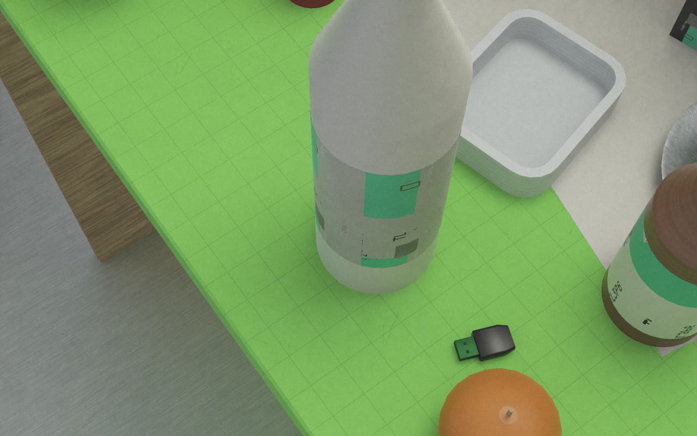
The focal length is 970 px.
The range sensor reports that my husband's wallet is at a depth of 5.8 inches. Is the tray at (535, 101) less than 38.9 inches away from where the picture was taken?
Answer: Yes.
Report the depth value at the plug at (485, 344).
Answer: Approx. 22.7 inches.
